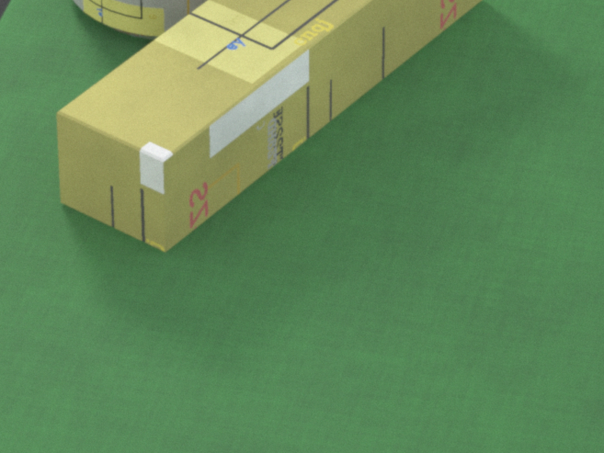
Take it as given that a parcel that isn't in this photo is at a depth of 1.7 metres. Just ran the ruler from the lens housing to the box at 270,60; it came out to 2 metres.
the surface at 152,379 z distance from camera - 1.9 metres.
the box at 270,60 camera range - 2 metres.
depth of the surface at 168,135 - 1.95 metres.
